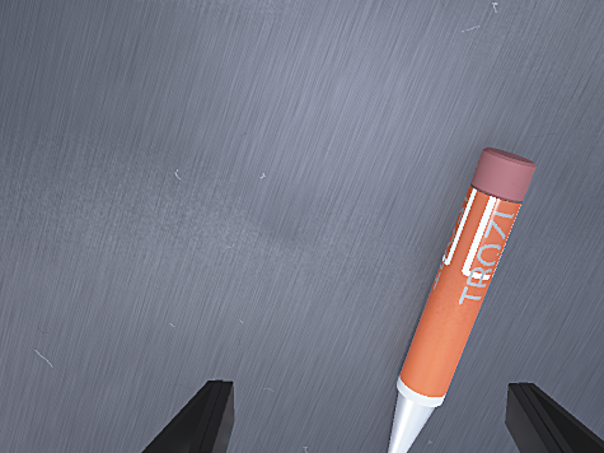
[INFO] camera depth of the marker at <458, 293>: 22 centimeters
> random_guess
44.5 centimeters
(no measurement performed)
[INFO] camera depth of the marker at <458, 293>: 22 centimeters
